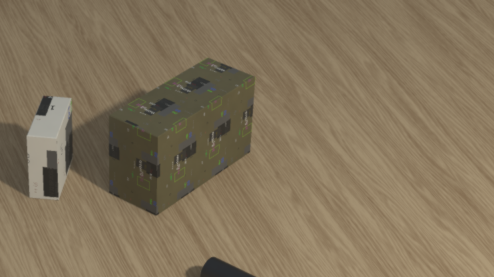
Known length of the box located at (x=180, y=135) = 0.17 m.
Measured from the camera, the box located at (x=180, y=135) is 1.23 m away.
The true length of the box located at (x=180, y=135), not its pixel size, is 0.17 m.
